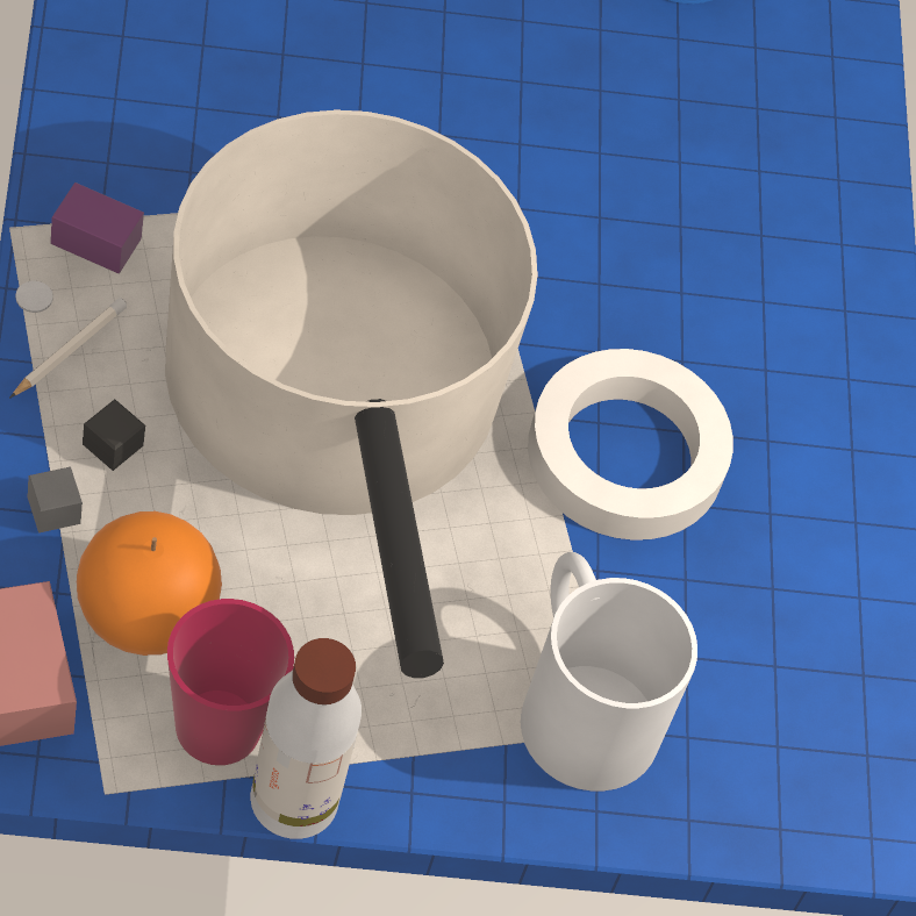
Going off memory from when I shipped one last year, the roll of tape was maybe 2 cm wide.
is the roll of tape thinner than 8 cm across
no
